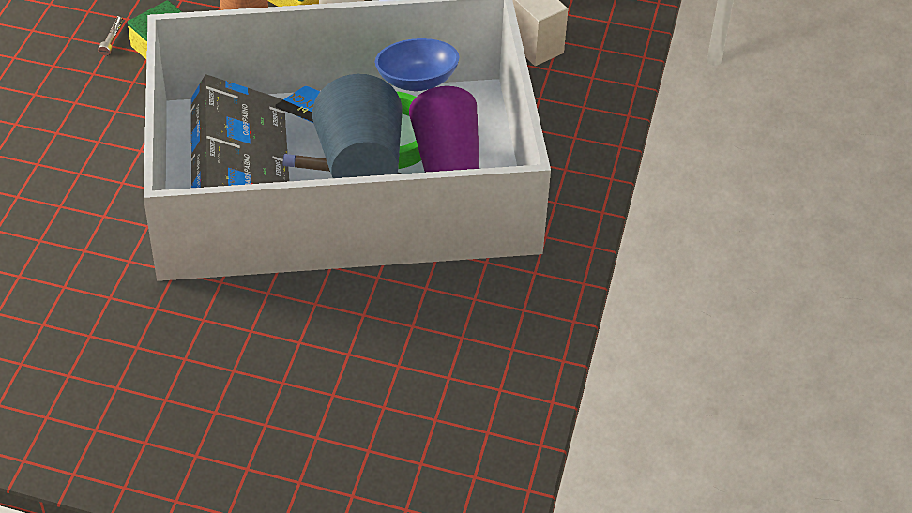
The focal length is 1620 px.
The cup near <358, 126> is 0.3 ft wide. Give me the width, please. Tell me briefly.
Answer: 0.3 ft
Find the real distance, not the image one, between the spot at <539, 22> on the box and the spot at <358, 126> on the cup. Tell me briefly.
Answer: 1 ft
